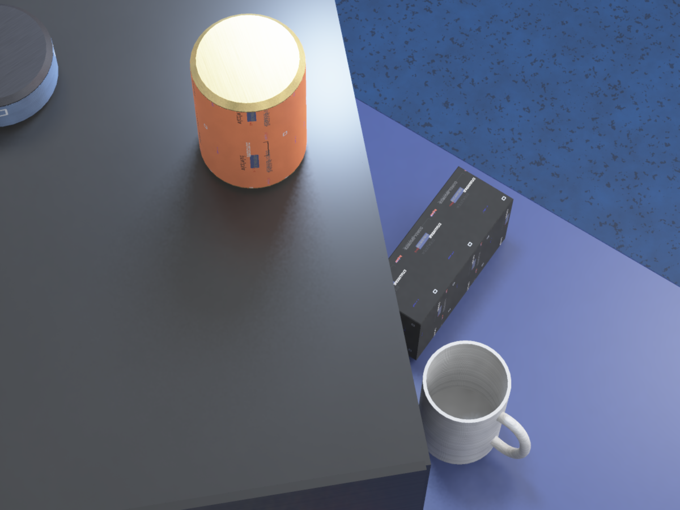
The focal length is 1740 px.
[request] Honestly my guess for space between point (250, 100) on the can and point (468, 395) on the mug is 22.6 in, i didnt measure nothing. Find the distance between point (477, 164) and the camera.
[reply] 101.1 in
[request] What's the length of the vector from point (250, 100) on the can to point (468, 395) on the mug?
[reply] 25.1 in
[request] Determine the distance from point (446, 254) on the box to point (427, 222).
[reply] 1.5 in
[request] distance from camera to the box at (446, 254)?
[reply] 64.4 in
